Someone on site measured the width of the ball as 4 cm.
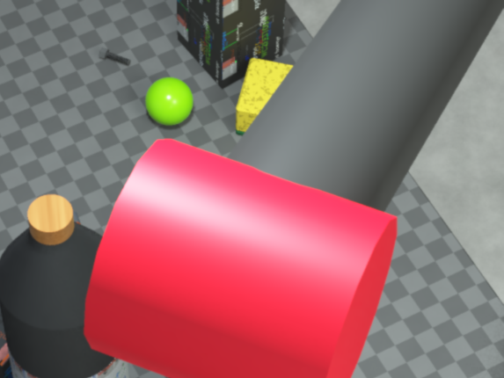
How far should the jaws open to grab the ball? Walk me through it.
Physical span ≈ 4.0 cm (your figure)
Answer: 4.0 cm
